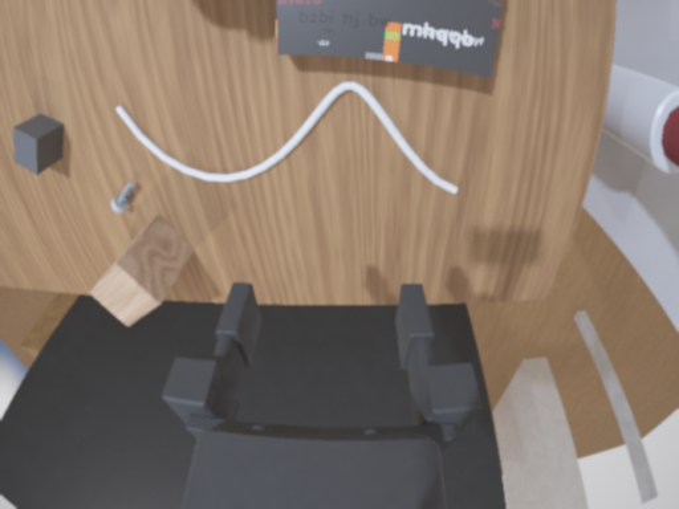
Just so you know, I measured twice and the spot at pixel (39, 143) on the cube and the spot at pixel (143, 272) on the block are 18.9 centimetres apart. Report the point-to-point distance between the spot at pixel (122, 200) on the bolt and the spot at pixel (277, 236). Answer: 18 centimetres
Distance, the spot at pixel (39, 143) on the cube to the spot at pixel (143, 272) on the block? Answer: 18.9 centimetres
